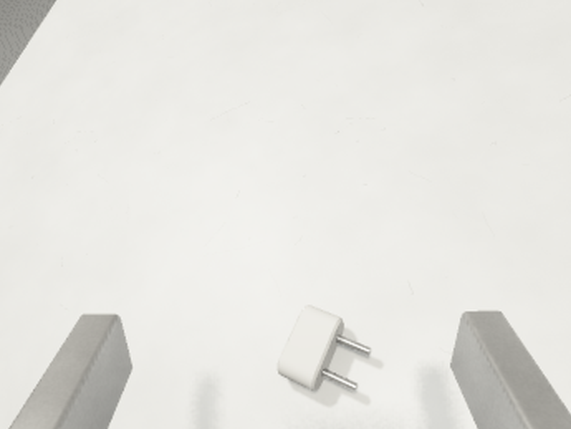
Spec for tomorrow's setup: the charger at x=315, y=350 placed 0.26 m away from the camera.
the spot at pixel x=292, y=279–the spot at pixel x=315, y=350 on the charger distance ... 0.05 m
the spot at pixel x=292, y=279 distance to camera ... 0.26 m
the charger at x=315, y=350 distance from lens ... 0.22 m
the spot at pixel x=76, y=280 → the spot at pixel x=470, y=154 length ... 0.28 m
